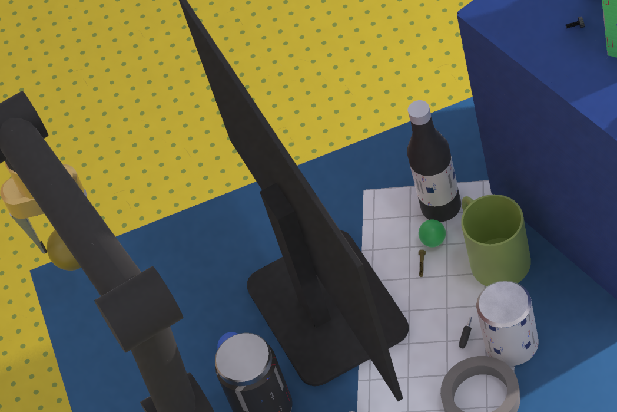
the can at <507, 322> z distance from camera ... 2.6 meters
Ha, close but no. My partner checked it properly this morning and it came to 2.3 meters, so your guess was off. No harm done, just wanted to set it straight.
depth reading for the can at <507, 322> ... 2.3 meters
